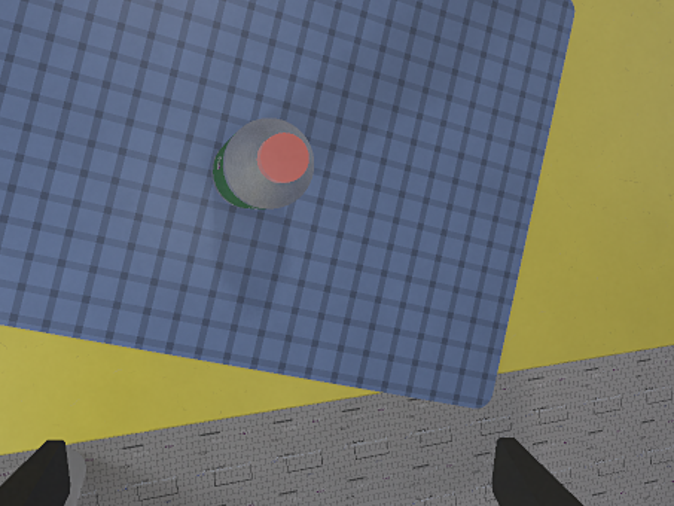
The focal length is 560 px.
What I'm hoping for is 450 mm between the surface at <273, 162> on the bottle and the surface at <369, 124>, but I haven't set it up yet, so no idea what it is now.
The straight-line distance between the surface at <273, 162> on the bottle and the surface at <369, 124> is 200 mm.
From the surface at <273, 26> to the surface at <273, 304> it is 244 mm.
